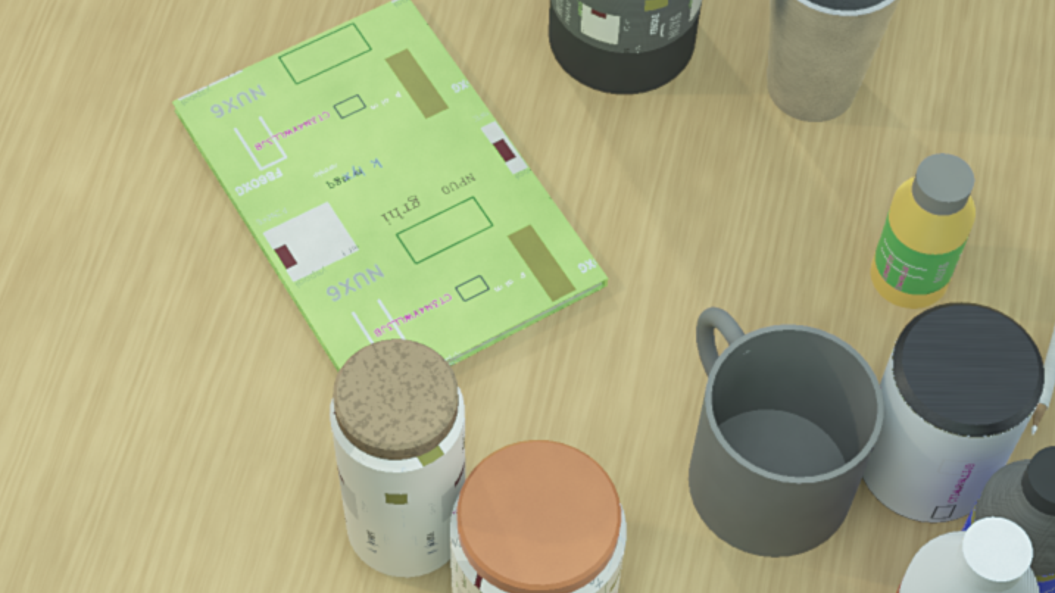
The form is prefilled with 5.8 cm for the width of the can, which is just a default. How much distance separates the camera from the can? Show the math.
True span ≈ 7.1 cm
Opposite edges: (880, 385), (1018, 440)
Span in pixels = √((1018 - 880)² + (440 - 385)²) = 149 px
Focal length ≈ 2020 px
Distance = focal length × true span / span in pixels = 2020 × 7.1 / 149 = 96.3 cm
